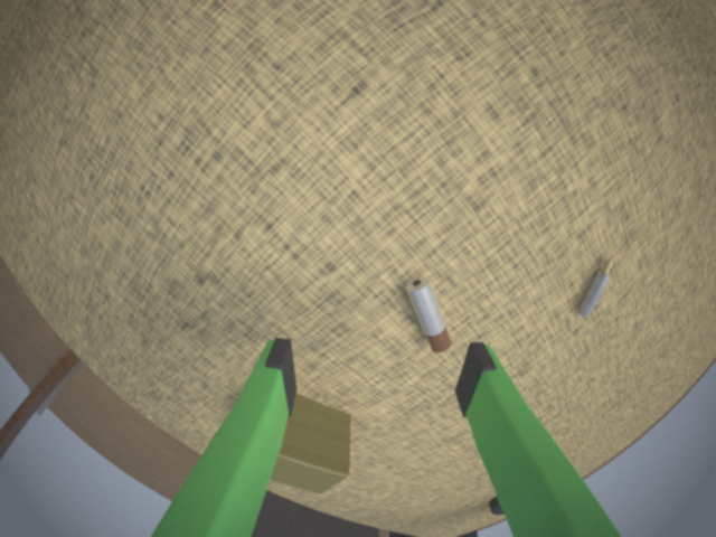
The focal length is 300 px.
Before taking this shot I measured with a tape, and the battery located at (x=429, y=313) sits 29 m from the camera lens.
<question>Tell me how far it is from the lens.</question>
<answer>About 0.166 m, going by the photo. Is 29 m a typo?</answer>
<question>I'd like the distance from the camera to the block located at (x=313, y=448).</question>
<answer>Roughly 0.177 m.</answer>
